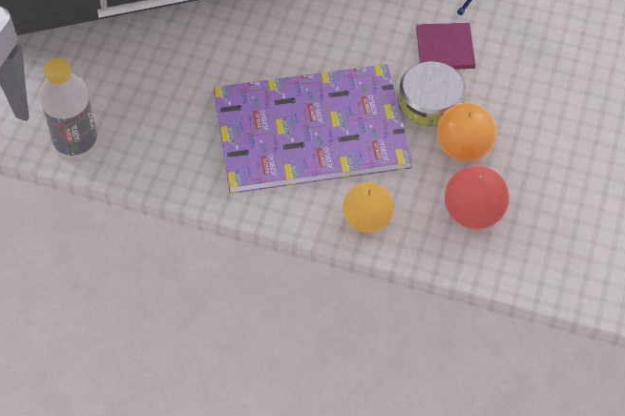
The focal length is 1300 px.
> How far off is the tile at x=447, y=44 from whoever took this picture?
1.73 m
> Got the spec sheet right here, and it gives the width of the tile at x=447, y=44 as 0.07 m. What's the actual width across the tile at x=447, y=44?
0.07 m
